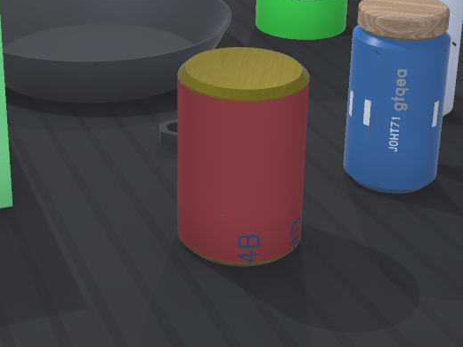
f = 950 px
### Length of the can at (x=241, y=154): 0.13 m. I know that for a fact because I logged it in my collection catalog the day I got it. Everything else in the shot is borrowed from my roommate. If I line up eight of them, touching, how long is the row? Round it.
1.04 m

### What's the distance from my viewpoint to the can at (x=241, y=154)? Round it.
roughly 0.53 m

